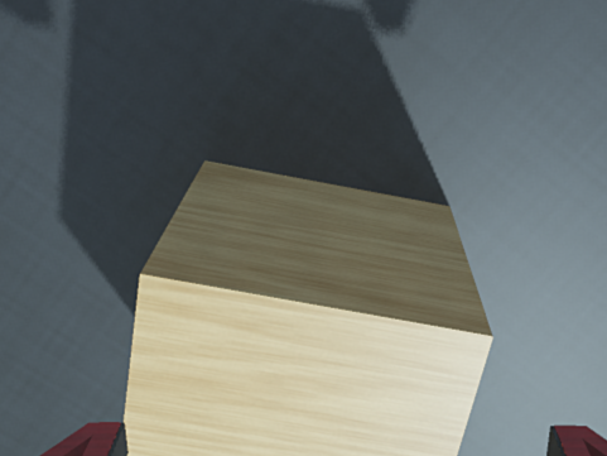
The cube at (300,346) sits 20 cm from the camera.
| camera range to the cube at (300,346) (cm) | 20 |
